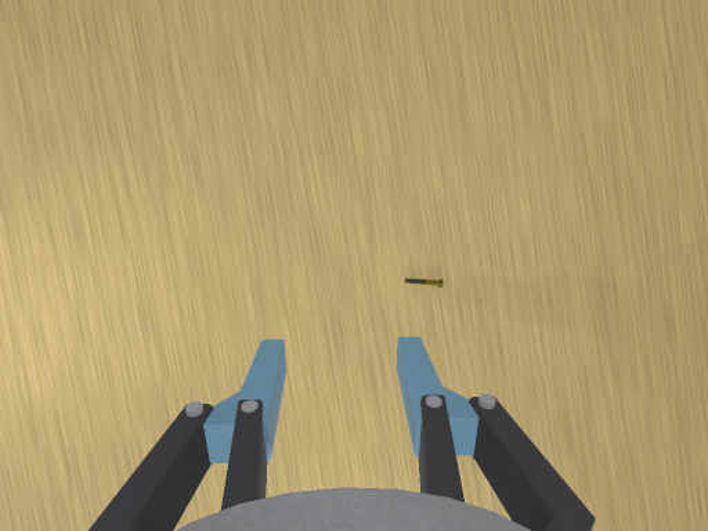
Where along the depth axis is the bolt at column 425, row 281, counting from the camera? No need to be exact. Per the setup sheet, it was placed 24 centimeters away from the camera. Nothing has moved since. 24 centimeters
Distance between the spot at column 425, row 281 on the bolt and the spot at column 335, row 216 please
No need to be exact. 6 centimeters
